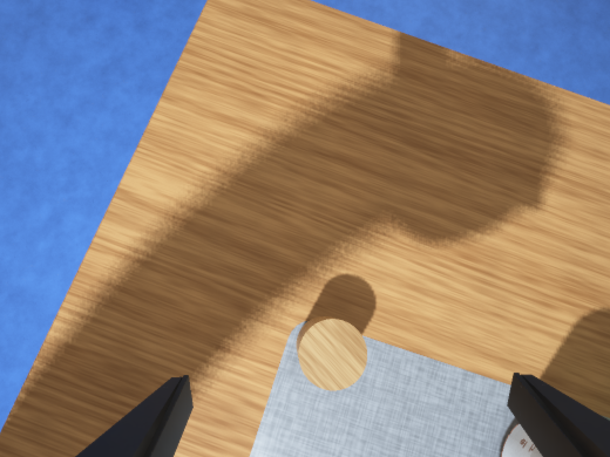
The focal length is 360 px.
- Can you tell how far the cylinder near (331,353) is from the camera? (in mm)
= 198
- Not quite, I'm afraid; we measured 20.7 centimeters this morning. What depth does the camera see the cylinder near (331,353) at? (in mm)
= 207
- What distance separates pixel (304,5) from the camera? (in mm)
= 315
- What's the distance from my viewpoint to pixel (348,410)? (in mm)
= 248
